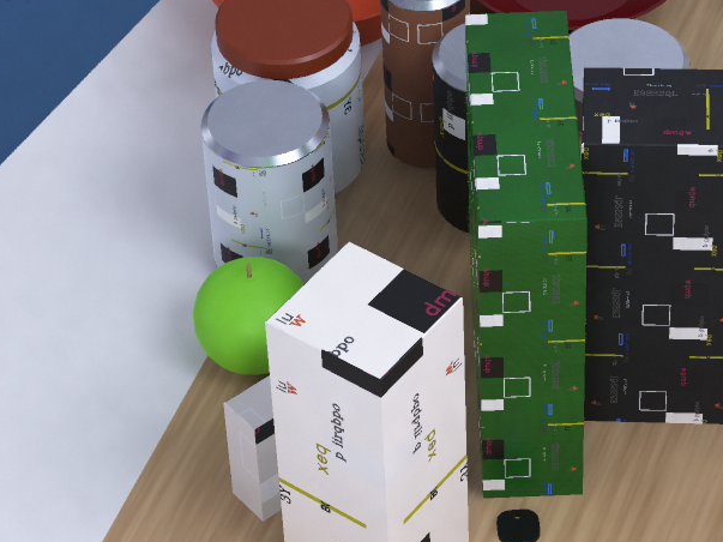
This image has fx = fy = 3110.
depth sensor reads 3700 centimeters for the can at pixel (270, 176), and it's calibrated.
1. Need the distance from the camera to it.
Roughly 176 centimeters. The 3700 centimeters figure must have the wrong number or unit.
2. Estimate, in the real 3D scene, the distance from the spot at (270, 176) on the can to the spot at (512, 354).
21 centimeters
